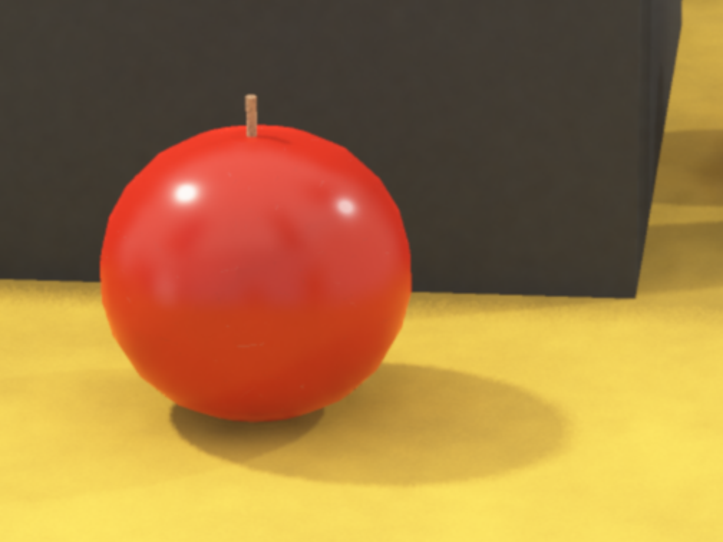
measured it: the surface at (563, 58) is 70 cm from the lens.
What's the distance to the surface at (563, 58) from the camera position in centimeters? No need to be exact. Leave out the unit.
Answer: 70
